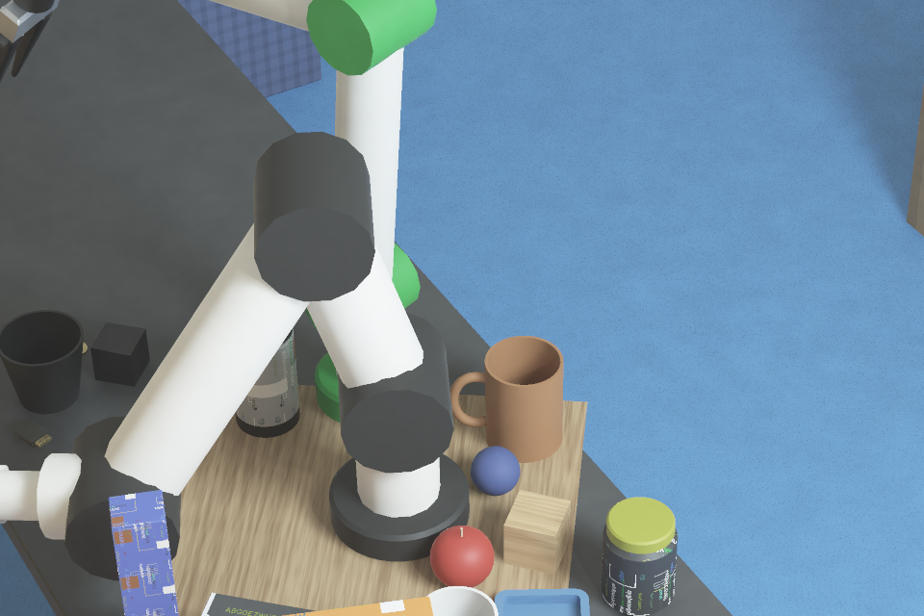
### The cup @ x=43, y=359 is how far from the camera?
2.48 meters

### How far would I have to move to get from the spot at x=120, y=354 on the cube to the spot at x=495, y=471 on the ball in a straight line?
0.42 meters

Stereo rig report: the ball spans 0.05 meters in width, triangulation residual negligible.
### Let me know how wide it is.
0.05 meters

